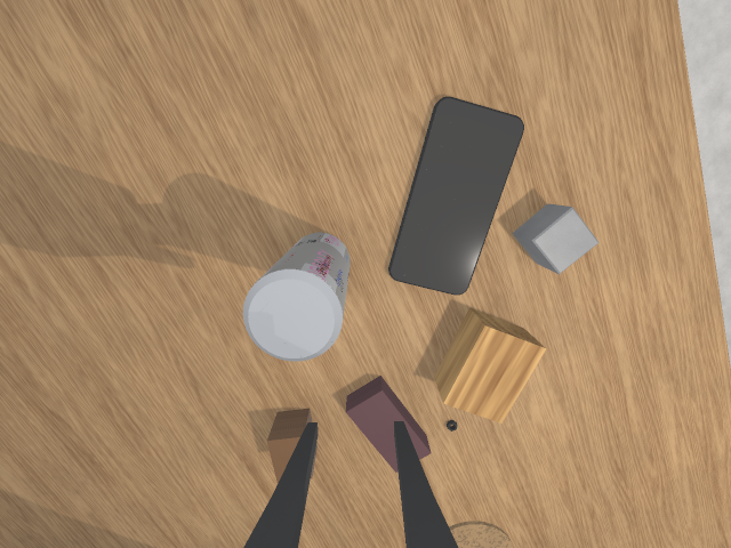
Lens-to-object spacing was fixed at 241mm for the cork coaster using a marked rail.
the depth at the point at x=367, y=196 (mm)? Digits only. 289
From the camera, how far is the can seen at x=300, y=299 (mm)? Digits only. 171
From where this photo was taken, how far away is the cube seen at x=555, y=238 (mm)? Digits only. 261
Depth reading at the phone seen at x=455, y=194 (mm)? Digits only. 281
